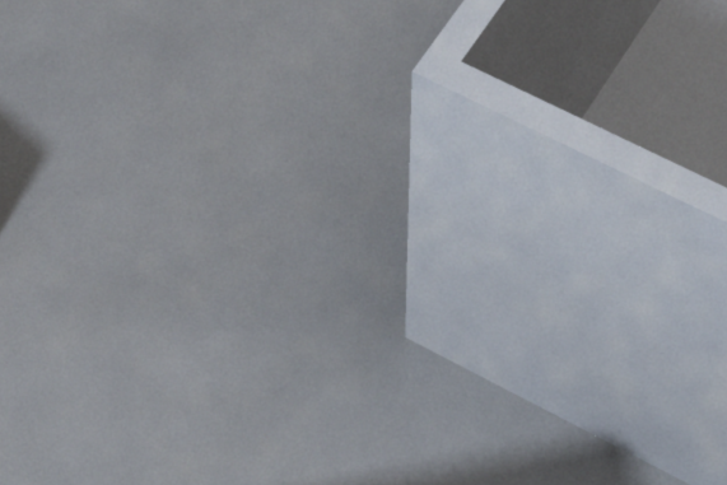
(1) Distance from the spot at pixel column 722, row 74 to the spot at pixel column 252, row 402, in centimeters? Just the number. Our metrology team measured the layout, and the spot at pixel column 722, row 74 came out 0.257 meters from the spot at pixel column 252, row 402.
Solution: 25.7
